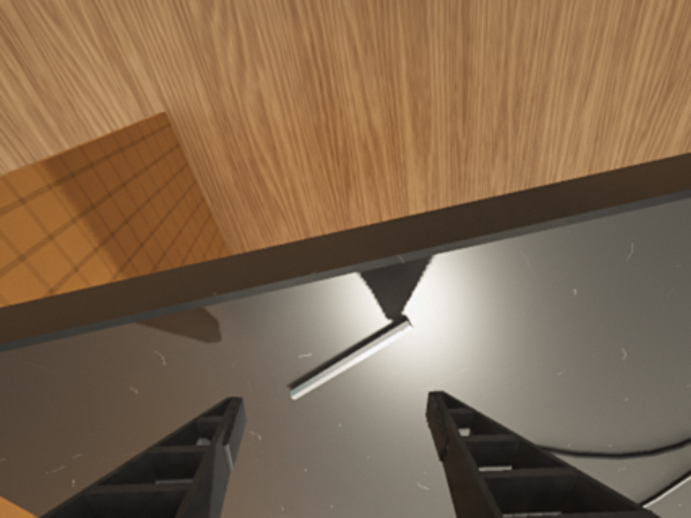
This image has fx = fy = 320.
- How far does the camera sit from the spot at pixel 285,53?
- ~79.1 cm
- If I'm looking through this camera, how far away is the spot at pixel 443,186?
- ~102.5 cm
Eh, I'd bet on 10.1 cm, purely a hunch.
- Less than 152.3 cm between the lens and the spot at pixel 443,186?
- yes
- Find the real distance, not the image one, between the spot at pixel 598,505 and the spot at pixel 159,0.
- ~101 cm
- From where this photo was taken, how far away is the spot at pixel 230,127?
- ~86.4 cm
